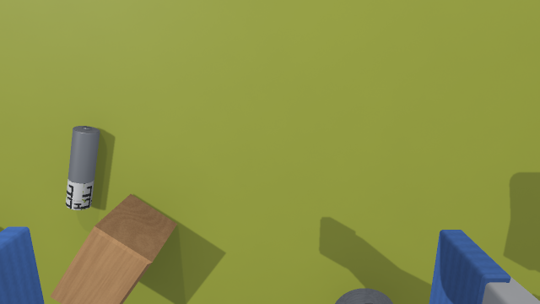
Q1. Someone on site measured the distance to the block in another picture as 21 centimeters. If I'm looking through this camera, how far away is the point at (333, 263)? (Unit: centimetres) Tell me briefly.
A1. About 23 centimeters.

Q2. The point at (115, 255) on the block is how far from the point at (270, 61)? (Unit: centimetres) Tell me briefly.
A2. Around 13.3 centimeters.

